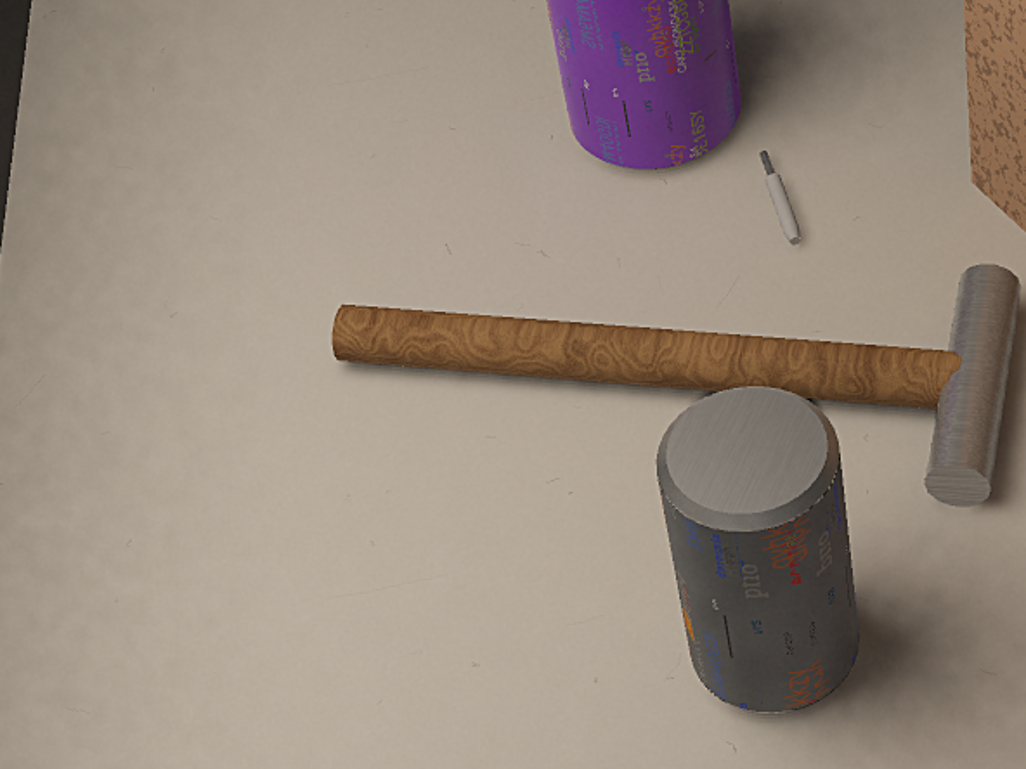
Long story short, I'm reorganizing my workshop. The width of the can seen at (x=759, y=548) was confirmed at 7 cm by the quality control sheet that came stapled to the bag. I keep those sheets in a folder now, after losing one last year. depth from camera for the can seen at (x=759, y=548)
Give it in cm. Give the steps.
Real size ≈ 7.0 cm (as stated)
Edge pixels: (673, 559), (849, 540)
Apparent size = √((849 − 673)² + (559 − 540)²) = 177 px
Focal length ≈ 2690 px
Depth = focal length × real size ÷ apparent size = 2690 × 7.0 ÷ 177 = 106.4 cm
